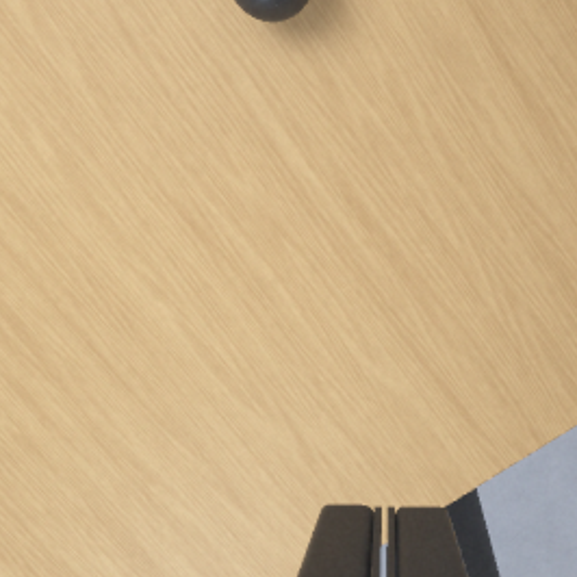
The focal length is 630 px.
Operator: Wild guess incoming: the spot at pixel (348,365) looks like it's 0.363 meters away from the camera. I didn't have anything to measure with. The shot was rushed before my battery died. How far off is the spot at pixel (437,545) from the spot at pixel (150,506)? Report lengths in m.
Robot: They're about 0.342 meters apart.
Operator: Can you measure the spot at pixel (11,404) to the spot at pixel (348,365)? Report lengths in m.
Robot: About 0.206 meters apart.
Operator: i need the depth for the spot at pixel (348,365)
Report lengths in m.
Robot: Looks like 0.366 meters.
